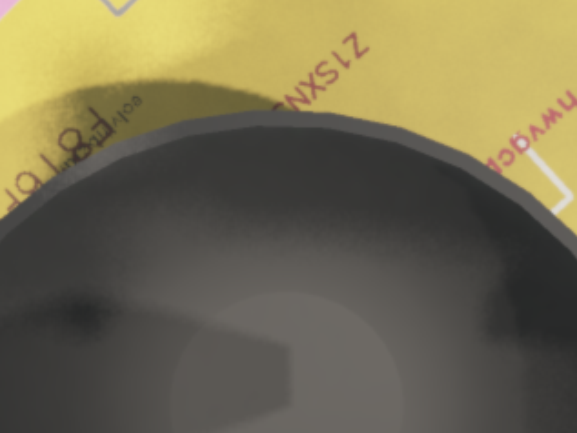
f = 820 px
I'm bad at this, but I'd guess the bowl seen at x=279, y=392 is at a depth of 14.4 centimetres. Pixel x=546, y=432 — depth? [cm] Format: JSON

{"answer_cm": 19.7}

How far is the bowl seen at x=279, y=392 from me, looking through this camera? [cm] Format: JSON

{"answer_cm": 21.9}

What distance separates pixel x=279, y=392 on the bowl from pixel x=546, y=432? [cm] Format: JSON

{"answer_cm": 6.8}

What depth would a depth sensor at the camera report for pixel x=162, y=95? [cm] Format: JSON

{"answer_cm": 21.4}

